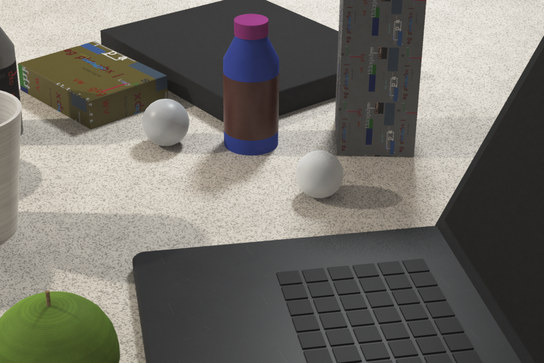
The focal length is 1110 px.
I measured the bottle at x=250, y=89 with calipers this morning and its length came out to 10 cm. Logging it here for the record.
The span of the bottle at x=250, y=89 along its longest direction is 10 cm.
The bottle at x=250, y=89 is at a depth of 76.7 cm.
